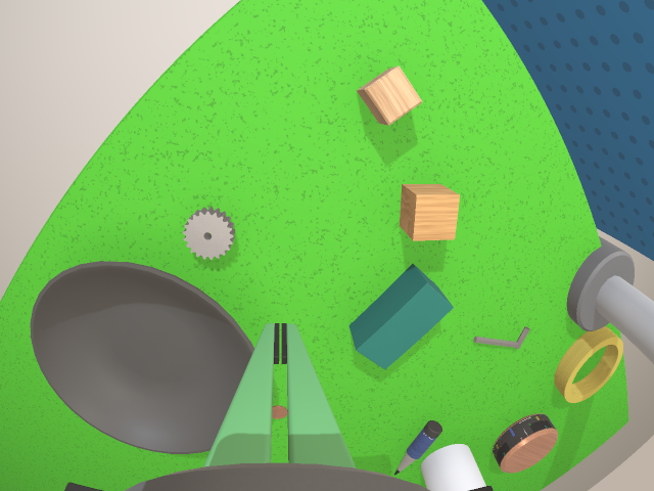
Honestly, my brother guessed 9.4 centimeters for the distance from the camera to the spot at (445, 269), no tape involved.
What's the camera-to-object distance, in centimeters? Roughly 27.6 centimeters.
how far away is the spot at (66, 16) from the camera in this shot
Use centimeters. Roughly 82.4 centimeters.
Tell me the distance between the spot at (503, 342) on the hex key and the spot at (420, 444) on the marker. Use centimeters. Roughly 13.7 centimeters.
